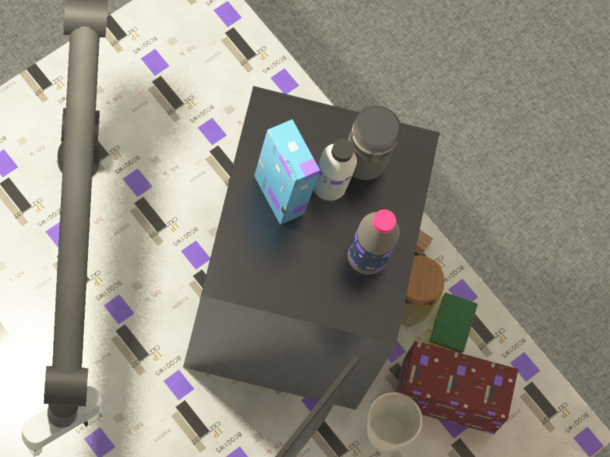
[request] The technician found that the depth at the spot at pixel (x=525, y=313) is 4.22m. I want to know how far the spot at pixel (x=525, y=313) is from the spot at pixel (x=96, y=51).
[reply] Straight line: 1.64m.
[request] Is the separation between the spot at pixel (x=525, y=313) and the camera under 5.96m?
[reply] yes
